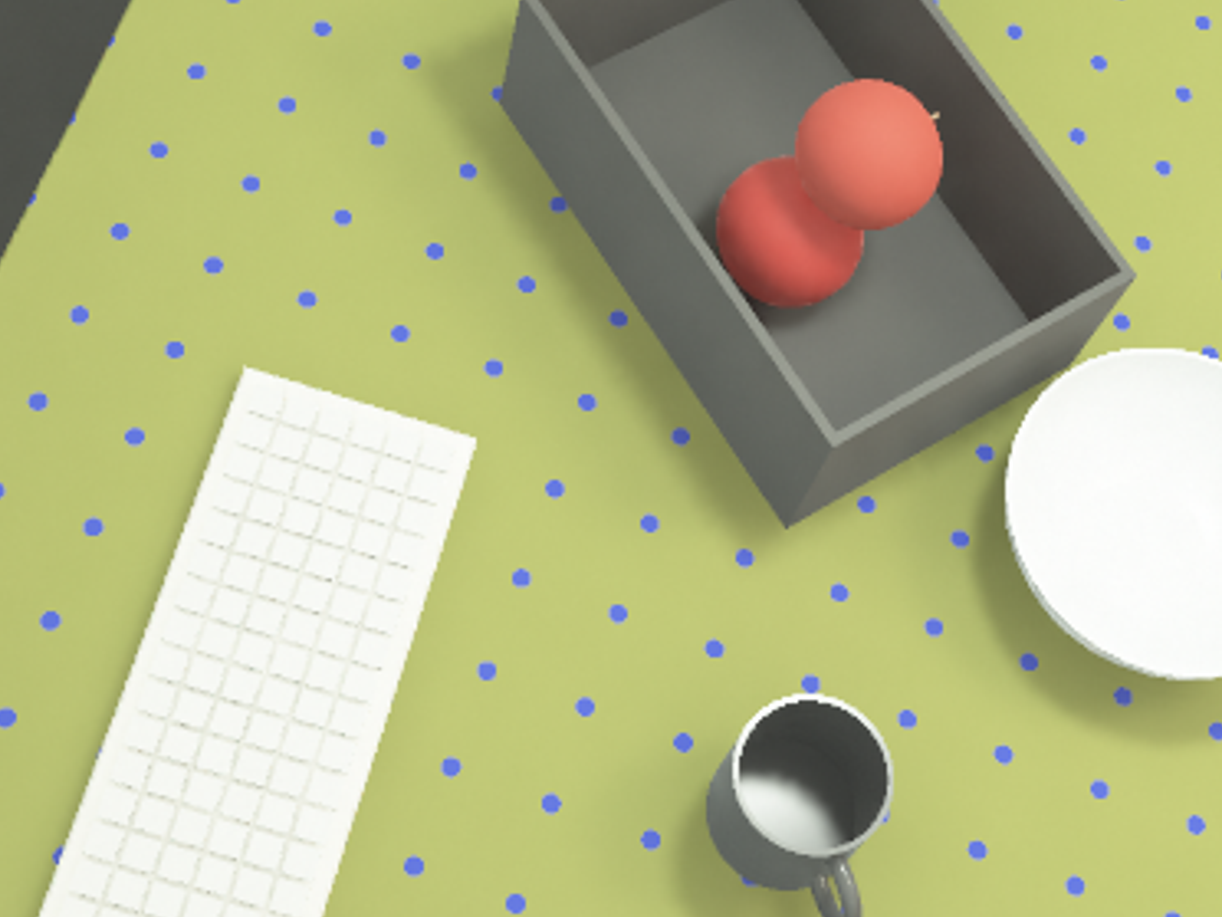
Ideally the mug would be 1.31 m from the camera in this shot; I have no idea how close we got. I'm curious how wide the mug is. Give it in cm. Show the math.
Depth: about 134.2 cm
Edge pixels: (730, 749), (869, 837)
Apparent size = sqrt((869 - 730)^2 + (837 - 749)^2) = 165 px
Focal length: about 2580 px
Actual size = depth * apparent size / focal length = 134.2 * 165 / 2580 = 8.6 cm
